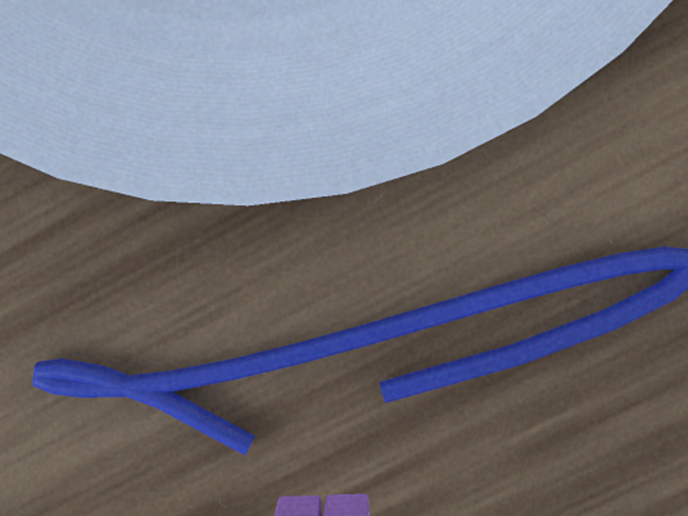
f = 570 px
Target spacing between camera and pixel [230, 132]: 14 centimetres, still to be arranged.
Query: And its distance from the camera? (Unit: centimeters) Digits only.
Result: 13.5
